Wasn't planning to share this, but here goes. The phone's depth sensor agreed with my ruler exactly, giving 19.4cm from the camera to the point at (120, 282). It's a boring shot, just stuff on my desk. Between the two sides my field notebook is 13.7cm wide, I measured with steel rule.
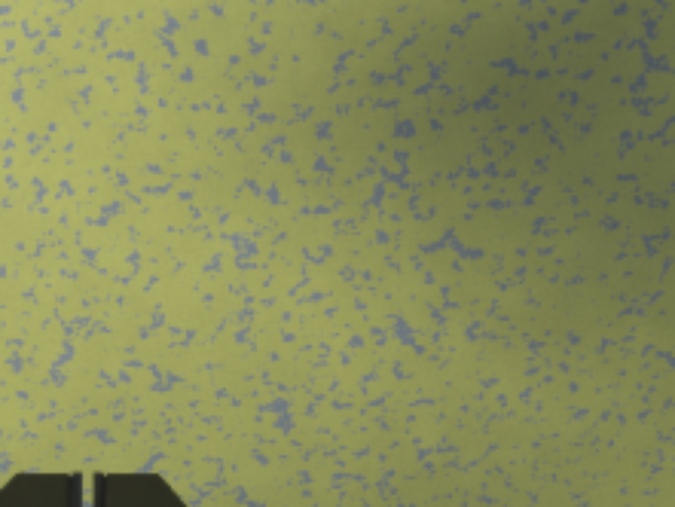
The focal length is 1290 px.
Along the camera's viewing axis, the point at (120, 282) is 19.4cm out.
